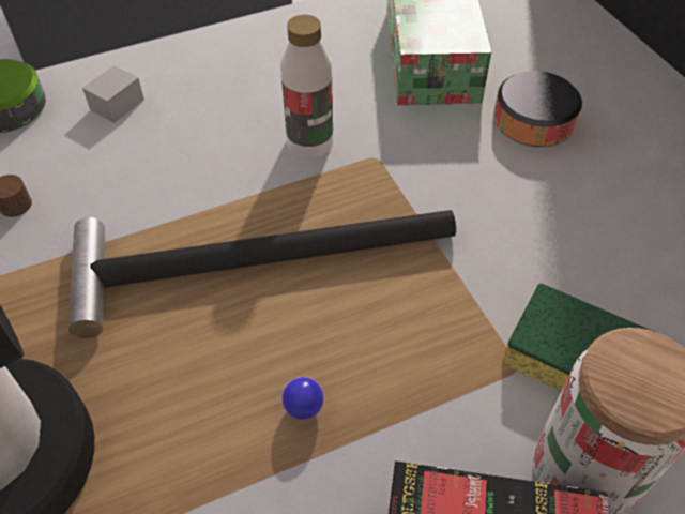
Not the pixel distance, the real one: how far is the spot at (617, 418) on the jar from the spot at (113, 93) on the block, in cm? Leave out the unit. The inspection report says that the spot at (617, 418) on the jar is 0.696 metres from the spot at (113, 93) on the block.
69.6
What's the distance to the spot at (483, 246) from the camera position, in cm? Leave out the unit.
80.5
